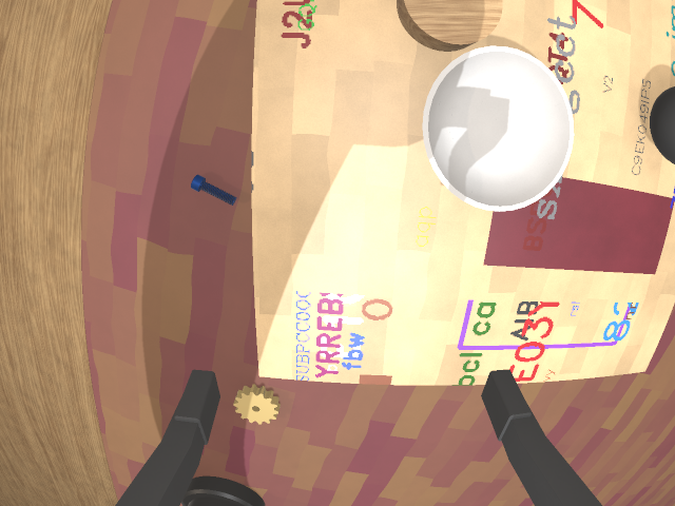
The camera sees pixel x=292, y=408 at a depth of 28.4 centimeters.
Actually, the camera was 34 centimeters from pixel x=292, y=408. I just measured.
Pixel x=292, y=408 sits 34 centimeters from the camera.
